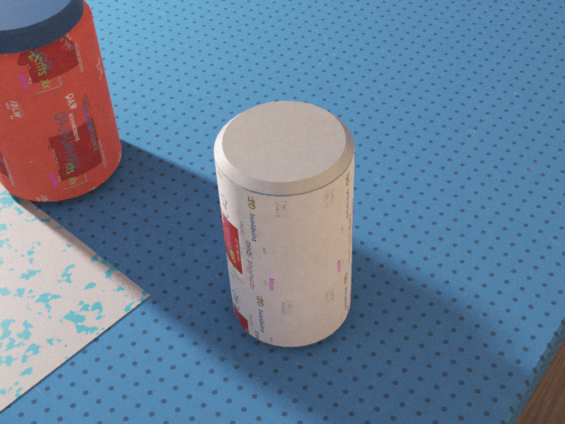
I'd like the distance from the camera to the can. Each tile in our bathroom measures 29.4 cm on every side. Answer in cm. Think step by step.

True size: about 6.3 cm
Edges: (223, 224), (352, 224)
Apparent size = 352 - 223 = 129 px
Focal length: about 890 px
Distance = focal length * true size / apparent size = 890 * 6.3 / 129 = 43.5 cm
